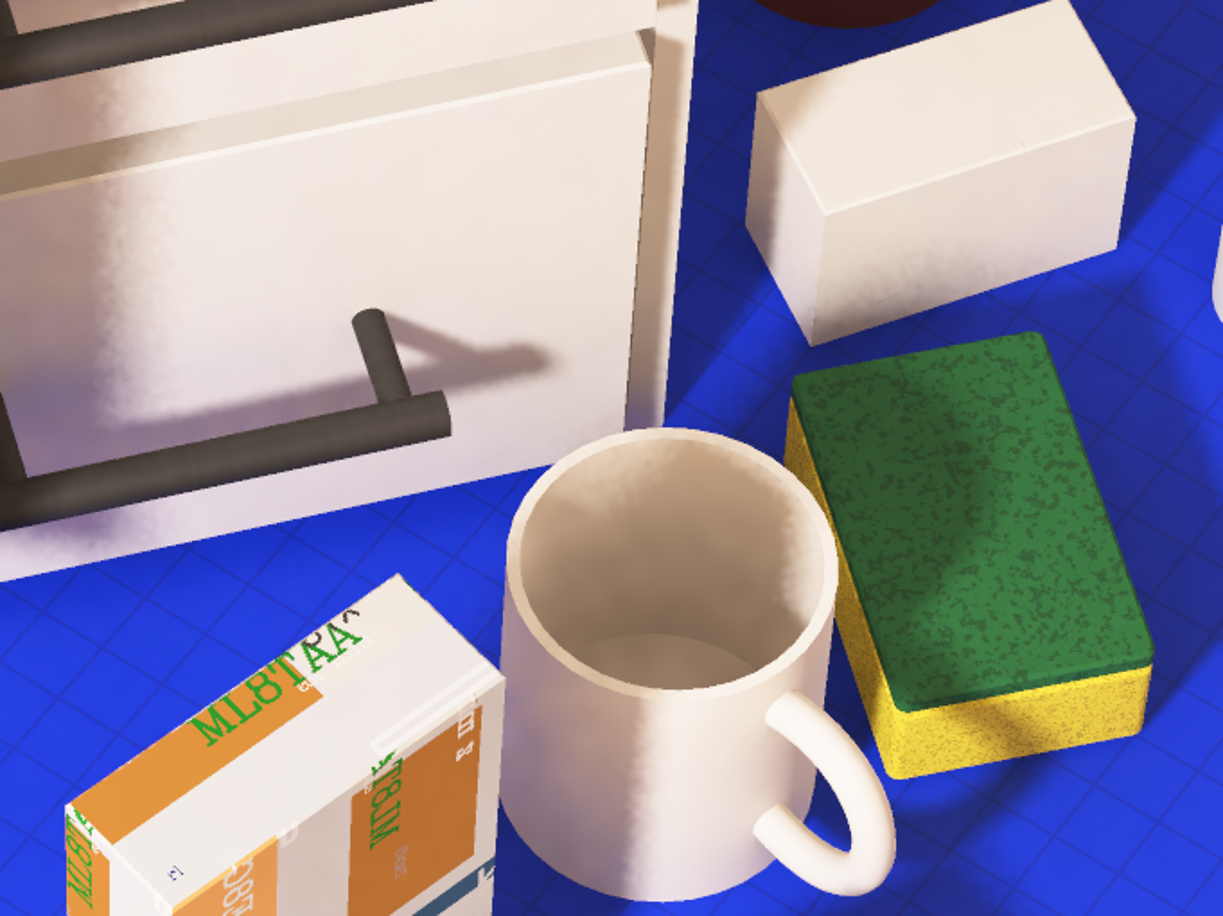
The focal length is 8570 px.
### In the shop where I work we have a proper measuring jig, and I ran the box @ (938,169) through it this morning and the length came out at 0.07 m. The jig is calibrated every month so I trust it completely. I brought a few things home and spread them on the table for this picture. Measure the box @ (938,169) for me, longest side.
It's 0.07 m long.

